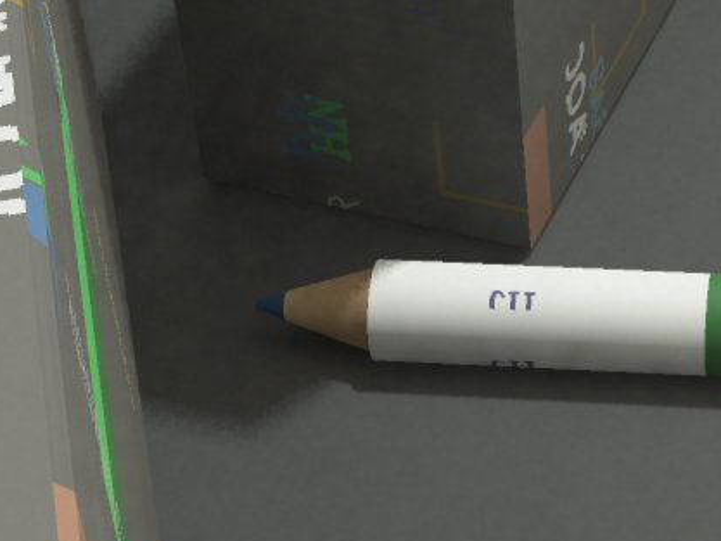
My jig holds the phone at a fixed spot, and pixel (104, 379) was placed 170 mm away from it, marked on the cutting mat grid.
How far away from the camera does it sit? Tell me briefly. The depth is 170 mm.
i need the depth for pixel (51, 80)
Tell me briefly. That's 168 mm.
